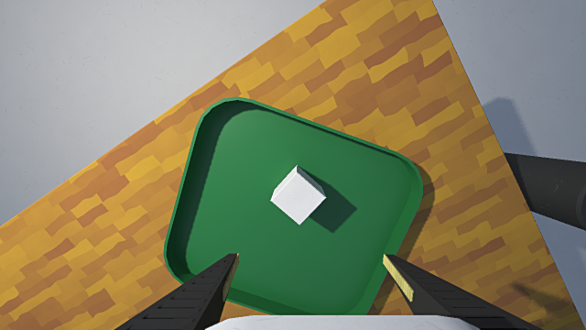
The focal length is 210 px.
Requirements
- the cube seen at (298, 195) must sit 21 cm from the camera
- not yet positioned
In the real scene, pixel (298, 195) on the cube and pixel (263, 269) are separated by 14 cm, point to point.
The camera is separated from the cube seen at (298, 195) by 24 cm.
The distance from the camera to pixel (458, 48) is 86 cm.
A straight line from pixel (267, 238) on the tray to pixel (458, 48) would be 106 cm long.
